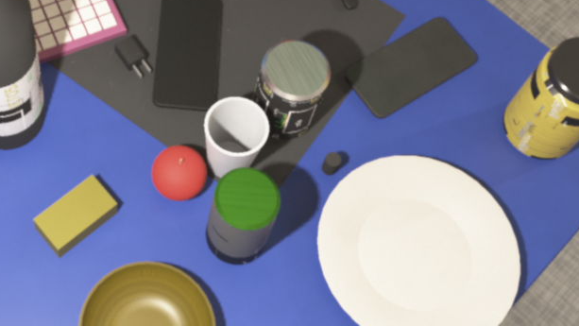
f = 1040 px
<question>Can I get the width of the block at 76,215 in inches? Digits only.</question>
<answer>1.9</answer>
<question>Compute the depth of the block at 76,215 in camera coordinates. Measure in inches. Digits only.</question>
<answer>43.5</answer>
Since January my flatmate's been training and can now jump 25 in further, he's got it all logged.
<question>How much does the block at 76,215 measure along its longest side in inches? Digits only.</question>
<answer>3.3</answer>
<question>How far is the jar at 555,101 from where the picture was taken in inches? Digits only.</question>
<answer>42.4</answer>
